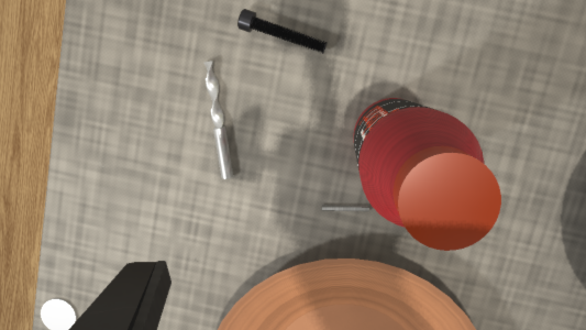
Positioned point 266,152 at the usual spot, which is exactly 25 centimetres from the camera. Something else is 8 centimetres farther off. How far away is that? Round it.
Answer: 33 centimetres
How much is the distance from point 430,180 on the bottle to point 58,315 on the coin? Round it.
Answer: roughly 26 centimetres
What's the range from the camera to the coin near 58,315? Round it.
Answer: roughly 28 centimetres
